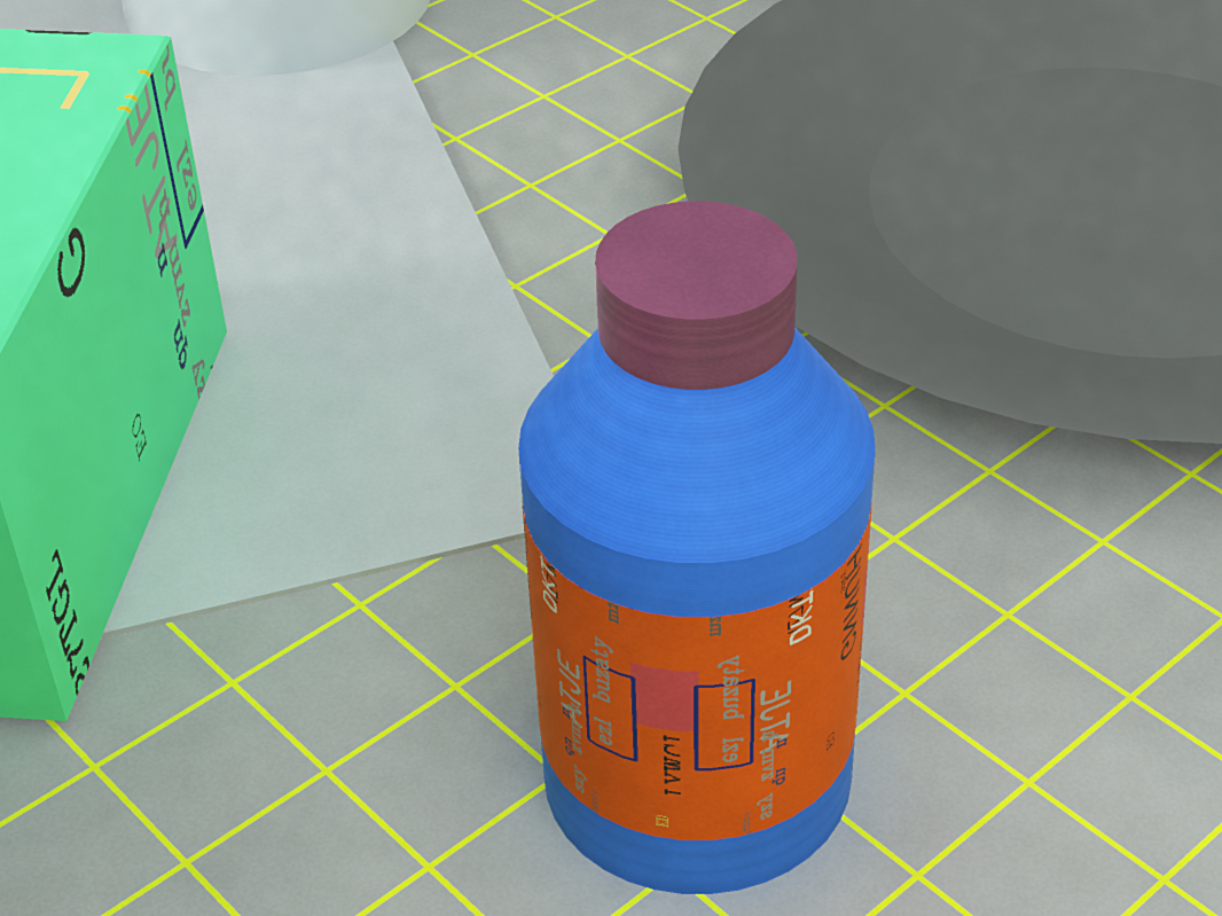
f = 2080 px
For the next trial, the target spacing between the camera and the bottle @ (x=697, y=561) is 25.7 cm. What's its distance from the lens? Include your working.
Physical size ≈ 5.5 cm
Opposite edges: (526, 558), (869, 536)
Size in the image = √((869 - 526)² + (558 - 536)²) = 344 px
Depth = focal length · physical size / size in the image = 2080 · 5.5 / 344 = 33.3 cm
